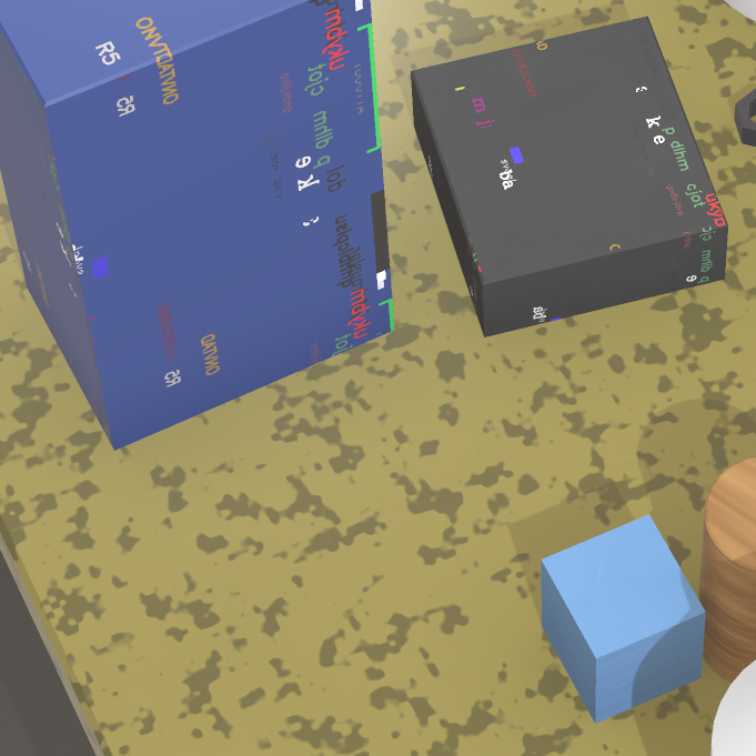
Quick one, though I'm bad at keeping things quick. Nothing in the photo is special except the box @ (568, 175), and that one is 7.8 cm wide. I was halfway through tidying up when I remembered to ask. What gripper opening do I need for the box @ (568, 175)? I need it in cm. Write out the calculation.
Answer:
Actual size = 7.8 cm (your figure)
So the width is 7.8 cm.
